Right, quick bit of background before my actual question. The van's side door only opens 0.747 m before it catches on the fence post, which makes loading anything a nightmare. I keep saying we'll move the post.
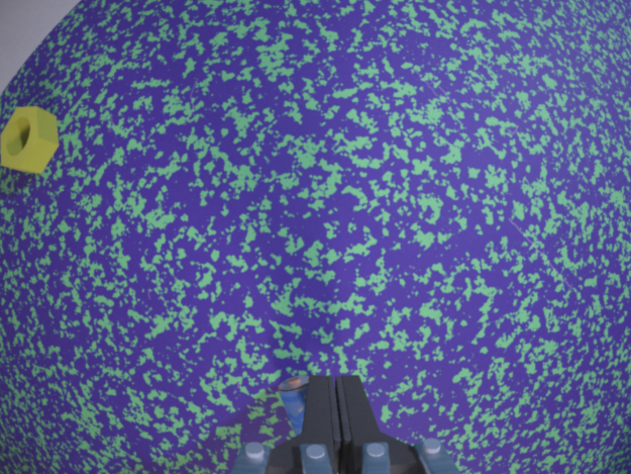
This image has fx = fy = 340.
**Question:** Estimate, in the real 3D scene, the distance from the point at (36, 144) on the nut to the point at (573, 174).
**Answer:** 0.267 m.

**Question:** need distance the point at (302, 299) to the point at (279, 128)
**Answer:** 0.07 m.

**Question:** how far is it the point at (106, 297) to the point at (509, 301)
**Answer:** 0.183 m.

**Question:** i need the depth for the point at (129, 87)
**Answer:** 0.136 m.

